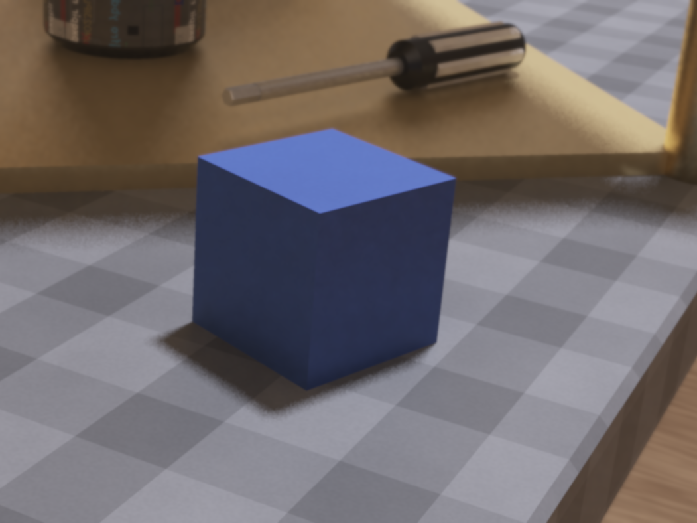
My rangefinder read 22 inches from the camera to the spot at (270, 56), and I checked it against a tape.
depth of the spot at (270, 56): 22 inches
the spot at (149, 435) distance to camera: 11 inches
